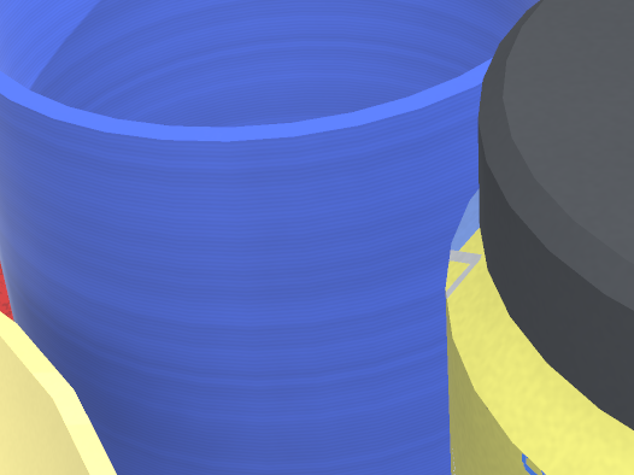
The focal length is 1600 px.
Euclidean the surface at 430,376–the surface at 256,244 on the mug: 35 mm
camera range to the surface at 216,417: 217 mm
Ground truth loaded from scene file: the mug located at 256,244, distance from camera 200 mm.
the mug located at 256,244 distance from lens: 200 mm
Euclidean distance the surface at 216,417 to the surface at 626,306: 112 mm
